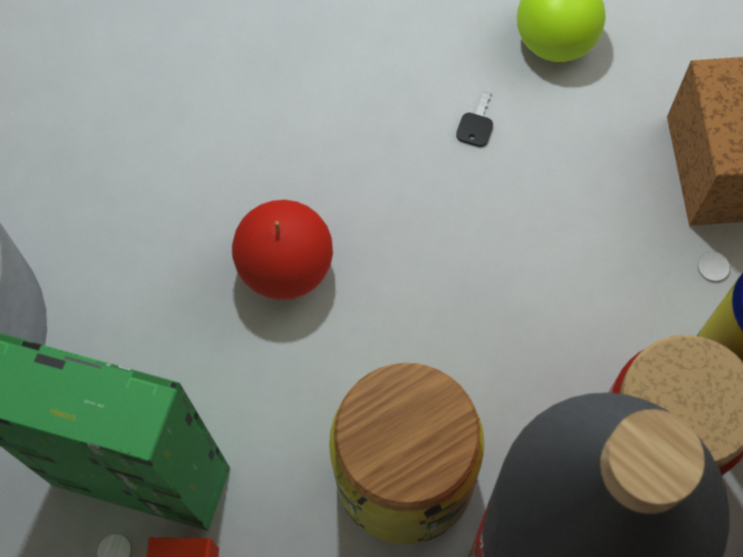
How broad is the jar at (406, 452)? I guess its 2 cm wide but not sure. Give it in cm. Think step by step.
Depth ≈ 57.8 cm
Opposite edges: (330, 433), (478, 472)
Span in pixels = √((478 − 330)² + (472 − 433)²) = 153 px
Focal length ≈ 1130 px
Actual span = depth × span in pixels / focal length = 57.8 × 153 / 1130 = 7.8 cm
